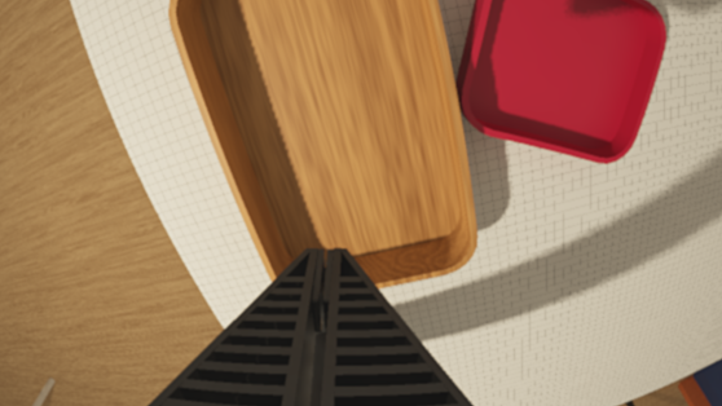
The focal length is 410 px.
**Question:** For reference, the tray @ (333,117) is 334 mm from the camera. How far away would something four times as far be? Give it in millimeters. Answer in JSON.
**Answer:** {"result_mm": 1336}

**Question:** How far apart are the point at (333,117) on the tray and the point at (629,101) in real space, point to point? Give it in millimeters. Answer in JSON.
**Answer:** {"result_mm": 278}

